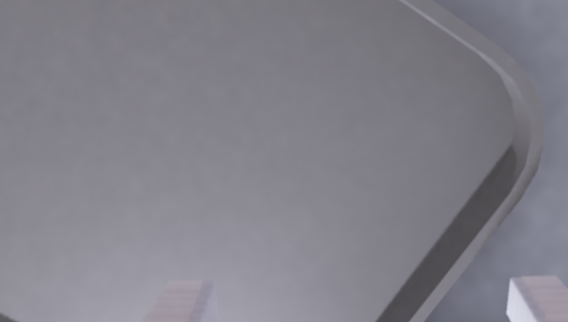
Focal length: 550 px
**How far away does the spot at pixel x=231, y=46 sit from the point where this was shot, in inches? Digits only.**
7.2

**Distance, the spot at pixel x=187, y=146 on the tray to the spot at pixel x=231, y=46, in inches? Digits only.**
1.5

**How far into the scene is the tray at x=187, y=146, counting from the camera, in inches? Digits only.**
7.6

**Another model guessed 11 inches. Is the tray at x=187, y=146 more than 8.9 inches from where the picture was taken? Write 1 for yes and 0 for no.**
0

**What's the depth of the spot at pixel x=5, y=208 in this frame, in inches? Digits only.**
8.1

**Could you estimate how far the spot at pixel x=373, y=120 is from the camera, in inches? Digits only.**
7.4

